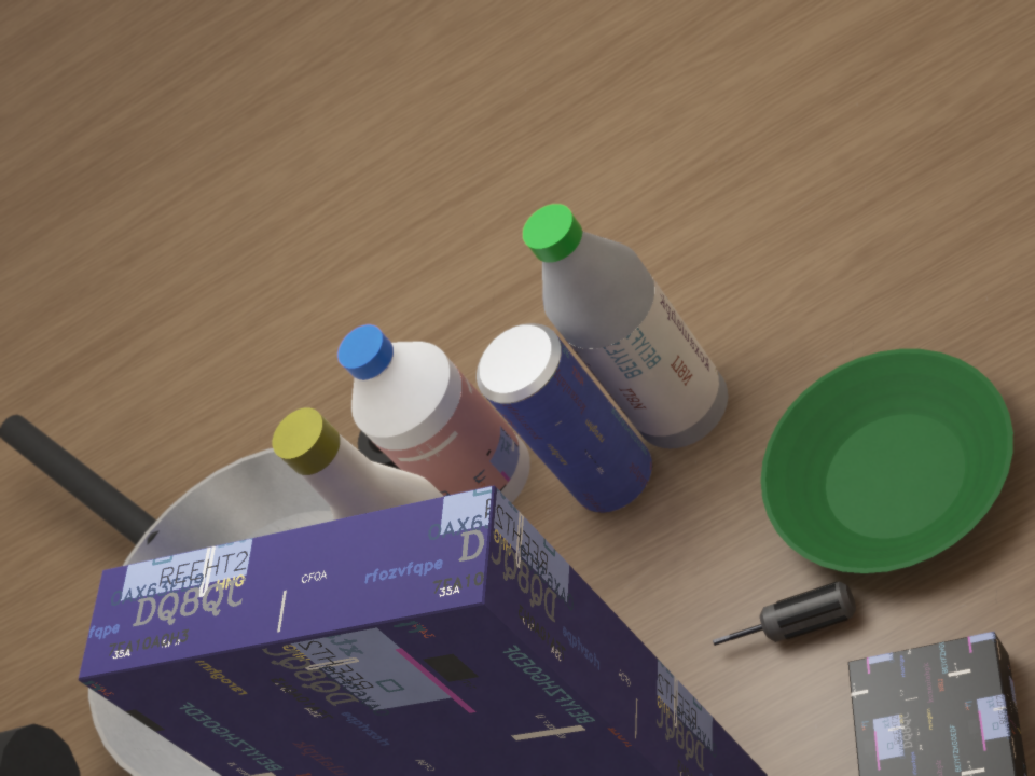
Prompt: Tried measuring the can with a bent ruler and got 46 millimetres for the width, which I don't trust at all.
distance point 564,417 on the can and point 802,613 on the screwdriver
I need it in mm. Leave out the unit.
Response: 171

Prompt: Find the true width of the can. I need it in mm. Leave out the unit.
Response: 52

